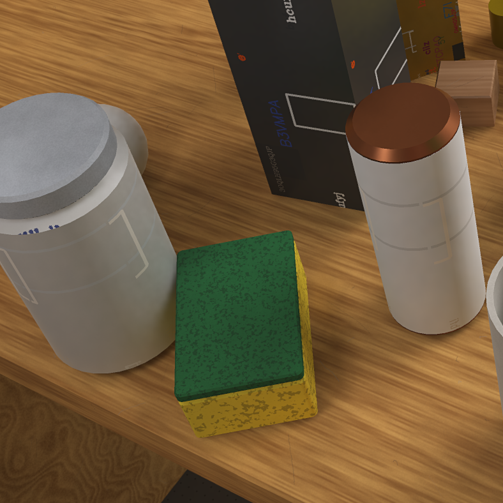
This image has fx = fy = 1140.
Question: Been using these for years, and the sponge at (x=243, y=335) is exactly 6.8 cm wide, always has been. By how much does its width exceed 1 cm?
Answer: 5.8 cm.

